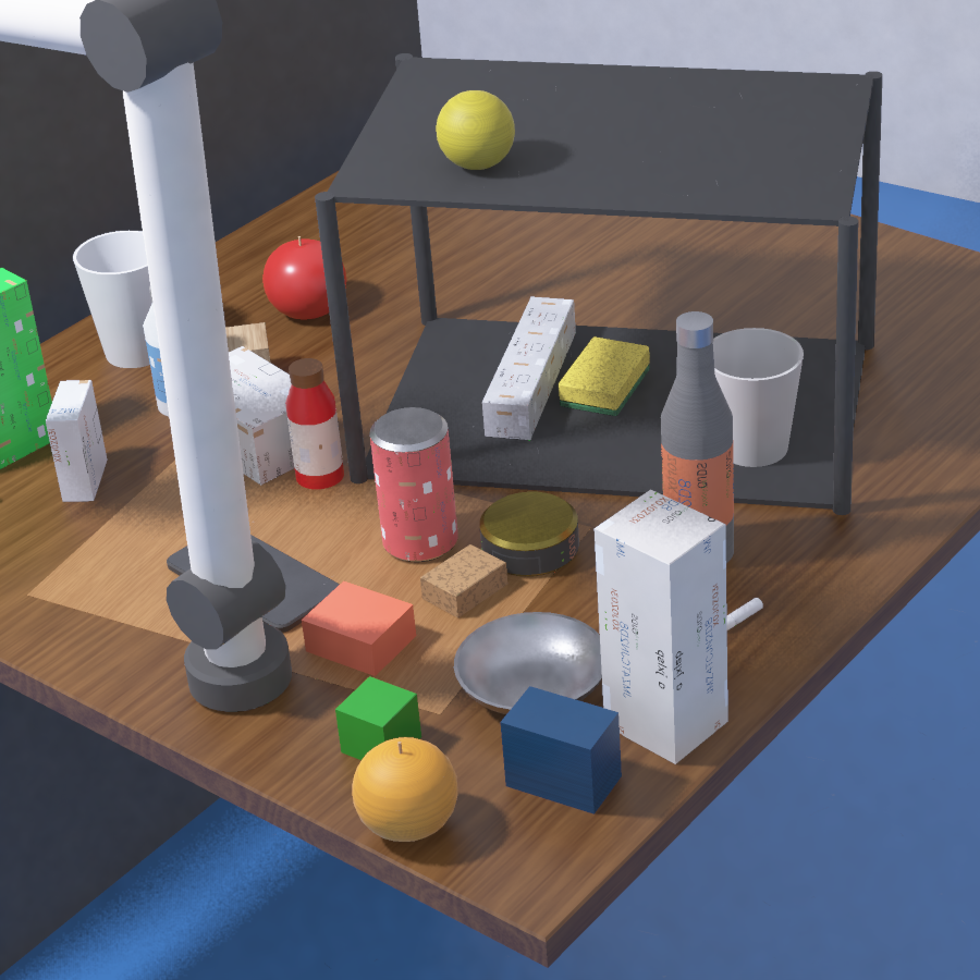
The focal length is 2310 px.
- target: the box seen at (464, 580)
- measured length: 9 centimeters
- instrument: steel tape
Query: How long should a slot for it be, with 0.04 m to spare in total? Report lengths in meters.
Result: 0.13 m
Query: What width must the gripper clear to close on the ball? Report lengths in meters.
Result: 0.09 m
